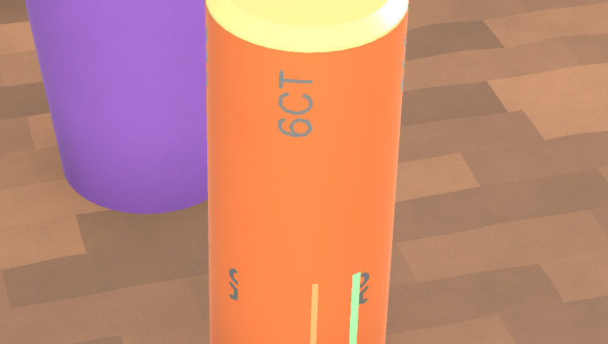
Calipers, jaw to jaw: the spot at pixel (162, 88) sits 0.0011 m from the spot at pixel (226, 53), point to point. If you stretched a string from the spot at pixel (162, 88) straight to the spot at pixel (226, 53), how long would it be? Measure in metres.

About 0.109 m, going by the photo. Is 0.0011 m a typo?

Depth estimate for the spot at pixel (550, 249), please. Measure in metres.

0.569 m

